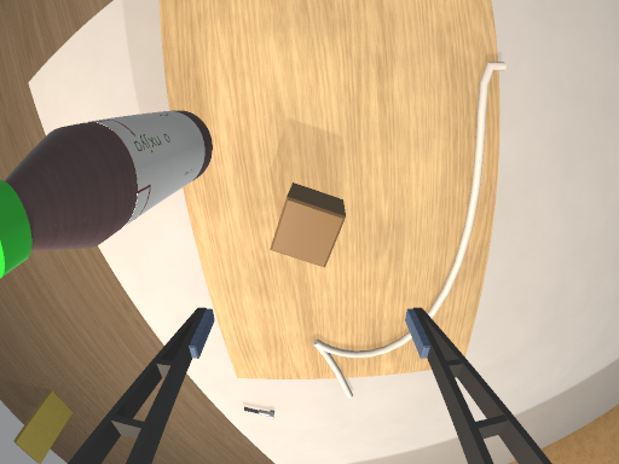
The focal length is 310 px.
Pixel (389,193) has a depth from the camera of 0.21 m.
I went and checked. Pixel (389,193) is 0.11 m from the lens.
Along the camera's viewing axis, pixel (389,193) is 0.11 m out.
